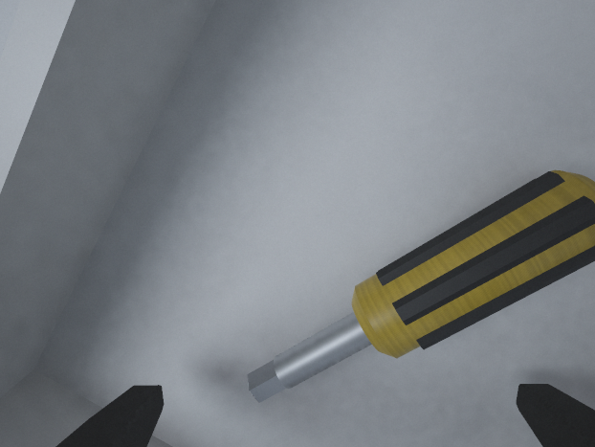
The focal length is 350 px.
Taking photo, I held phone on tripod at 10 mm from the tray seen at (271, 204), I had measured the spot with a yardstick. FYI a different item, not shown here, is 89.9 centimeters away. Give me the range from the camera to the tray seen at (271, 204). 10 mm can't be right. It looks like about 10 centimeters.
